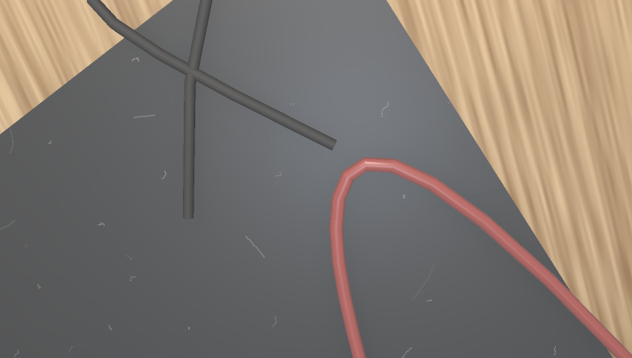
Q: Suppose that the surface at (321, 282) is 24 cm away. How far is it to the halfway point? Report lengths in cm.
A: 12 cm.
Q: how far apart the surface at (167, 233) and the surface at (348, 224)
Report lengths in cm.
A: 7.7 cm.
